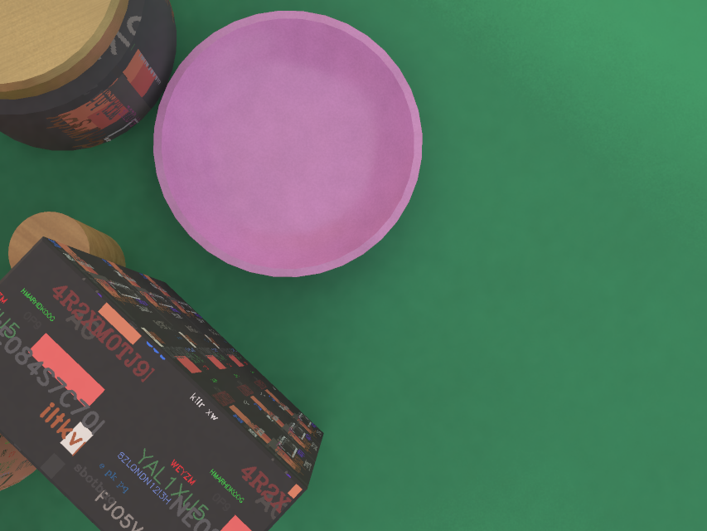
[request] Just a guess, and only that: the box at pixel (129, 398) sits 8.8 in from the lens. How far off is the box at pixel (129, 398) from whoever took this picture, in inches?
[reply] roughly 10.4 in
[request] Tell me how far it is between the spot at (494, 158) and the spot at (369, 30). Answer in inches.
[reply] roughly 2.7 in
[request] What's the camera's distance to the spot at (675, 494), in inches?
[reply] roughly 17.4 in
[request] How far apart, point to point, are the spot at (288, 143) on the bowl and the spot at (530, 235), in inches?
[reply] roughly 3.9 in
